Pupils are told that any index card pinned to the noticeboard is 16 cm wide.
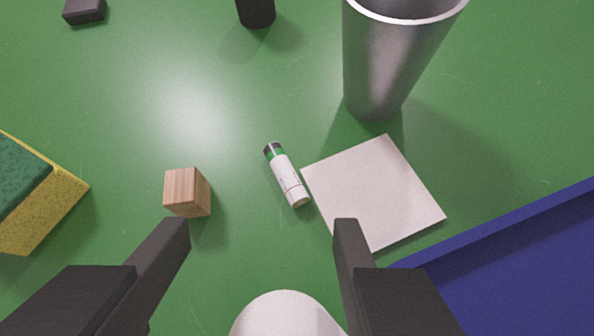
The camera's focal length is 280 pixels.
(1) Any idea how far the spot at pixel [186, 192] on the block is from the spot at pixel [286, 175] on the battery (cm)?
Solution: 6.5 cm.
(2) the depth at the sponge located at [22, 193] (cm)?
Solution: 17.1 cm.
